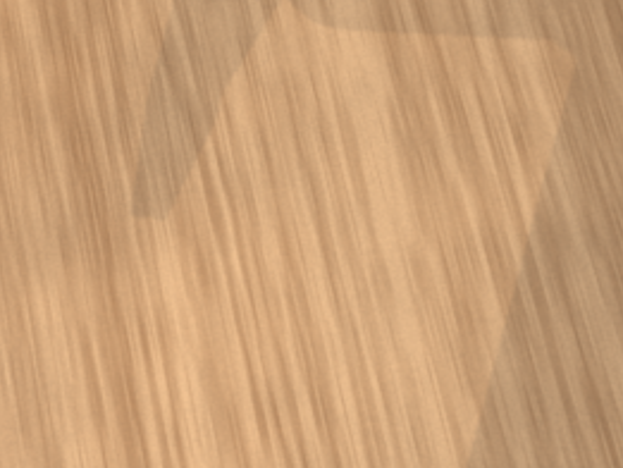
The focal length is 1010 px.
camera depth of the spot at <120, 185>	19.9 cm.
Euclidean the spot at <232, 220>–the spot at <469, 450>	6.2 cm.
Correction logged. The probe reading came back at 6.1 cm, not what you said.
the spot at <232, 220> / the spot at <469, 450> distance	6.1 cm.
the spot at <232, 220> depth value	19.1 cm.
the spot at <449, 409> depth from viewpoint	17.4 cm.
